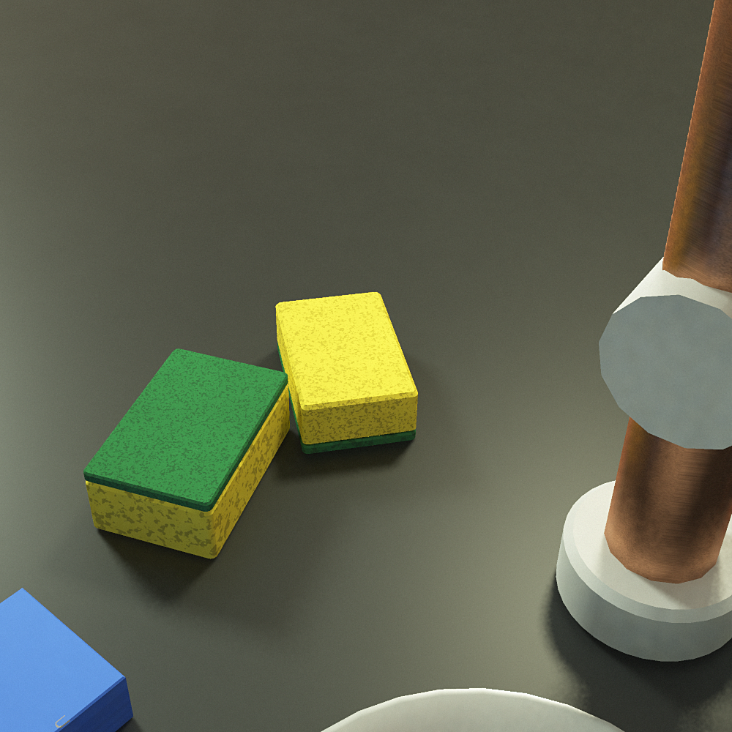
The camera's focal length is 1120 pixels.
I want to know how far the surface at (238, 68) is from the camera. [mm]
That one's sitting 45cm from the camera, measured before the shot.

450 millimetres

